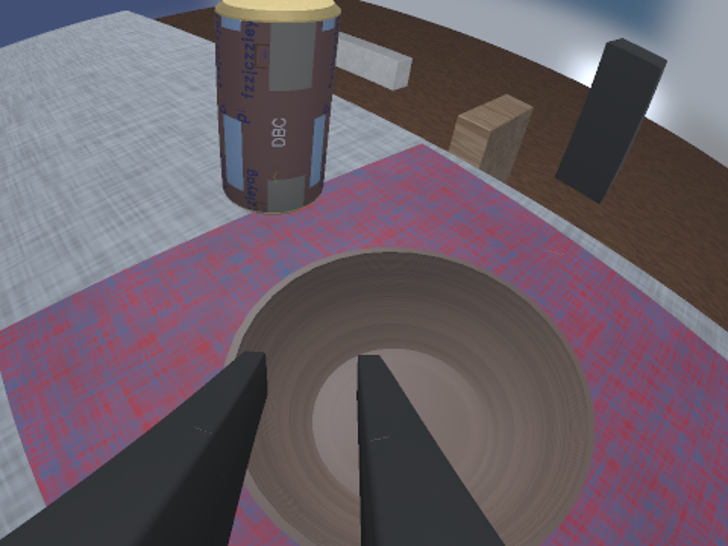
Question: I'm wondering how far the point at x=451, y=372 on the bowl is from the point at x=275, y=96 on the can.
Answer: 15.5 cm

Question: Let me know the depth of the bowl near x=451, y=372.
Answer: 19.2 cm

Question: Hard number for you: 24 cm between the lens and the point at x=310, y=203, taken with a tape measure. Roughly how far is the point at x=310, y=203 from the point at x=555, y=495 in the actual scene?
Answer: 18.8 cm

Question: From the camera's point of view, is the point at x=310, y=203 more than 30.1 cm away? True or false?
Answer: false

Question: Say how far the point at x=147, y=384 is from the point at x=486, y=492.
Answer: 13.3 cm

